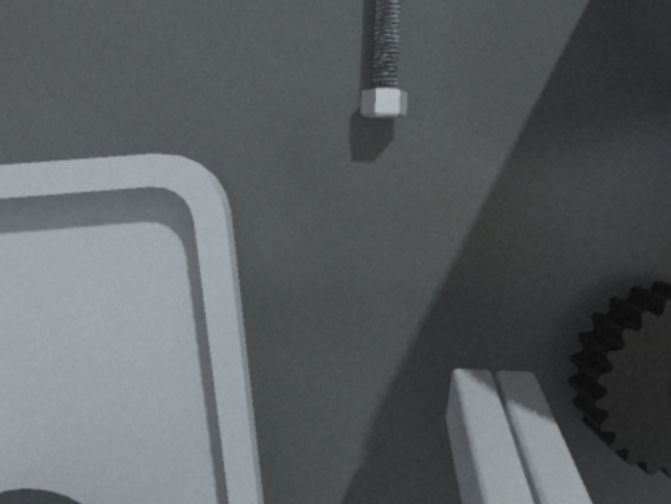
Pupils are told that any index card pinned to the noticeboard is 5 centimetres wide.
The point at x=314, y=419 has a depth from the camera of 14 centimetres.
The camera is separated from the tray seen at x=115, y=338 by 13 centimetres.
